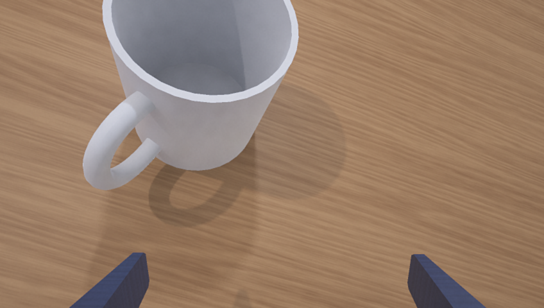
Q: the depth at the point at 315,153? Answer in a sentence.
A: The point at 315,153 sits 23.5 cm from the camera.
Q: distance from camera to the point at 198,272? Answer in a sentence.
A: Along the camera's viewing axis, the point at 198,272 is 19.2 cm out.
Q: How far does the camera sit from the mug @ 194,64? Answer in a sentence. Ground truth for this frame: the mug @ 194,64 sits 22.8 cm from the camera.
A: In camera coordinates, the mug @ 194,64 has a depth of 22.8 cm.
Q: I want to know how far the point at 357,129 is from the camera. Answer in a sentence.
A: Seen from the camera, the point at 357,129 lies at a depth of 24.9 cm.
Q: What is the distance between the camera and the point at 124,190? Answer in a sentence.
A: The distance between the lens and the point at 124,190 is 19.6 cm.
